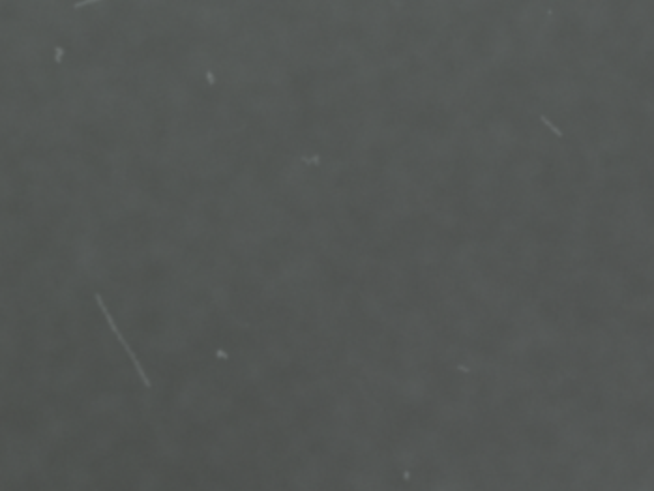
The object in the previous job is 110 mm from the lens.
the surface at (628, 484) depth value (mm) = 226
